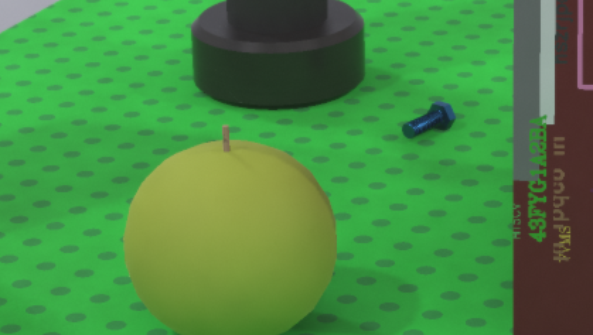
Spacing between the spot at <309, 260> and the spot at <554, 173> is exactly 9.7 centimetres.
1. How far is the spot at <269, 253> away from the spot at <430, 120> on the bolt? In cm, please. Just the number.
25
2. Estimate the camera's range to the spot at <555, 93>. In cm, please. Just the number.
83.3
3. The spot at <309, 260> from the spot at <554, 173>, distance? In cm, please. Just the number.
9.7
